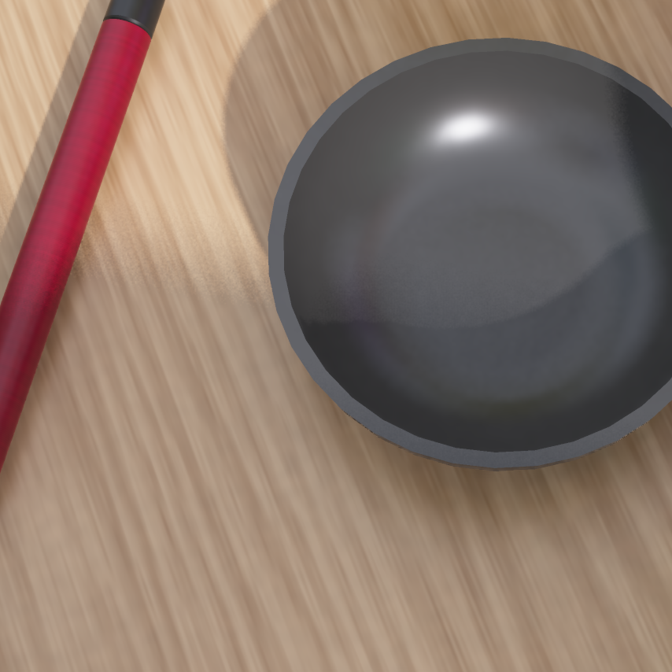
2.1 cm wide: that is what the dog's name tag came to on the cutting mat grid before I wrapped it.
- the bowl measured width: 8.9 cm
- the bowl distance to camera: 36.2 cm
